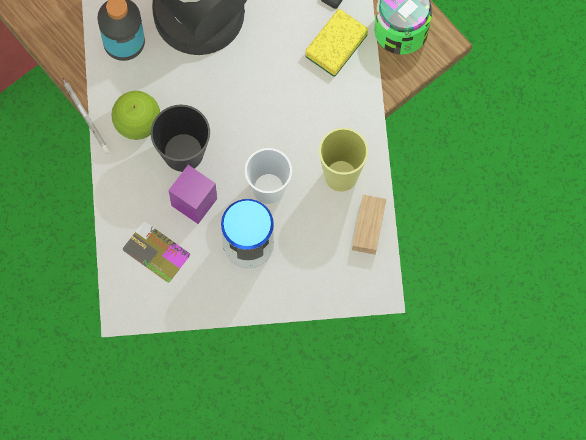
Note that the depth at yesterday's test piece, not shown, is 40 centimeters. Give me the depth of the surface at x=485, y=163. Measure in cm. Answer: 383 centimeters
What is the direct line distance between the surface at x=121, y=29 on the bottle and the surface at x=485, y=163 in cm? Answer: 123 centimeters
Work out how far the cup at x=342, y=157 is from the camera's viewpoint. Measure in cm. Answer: 283 centimeters
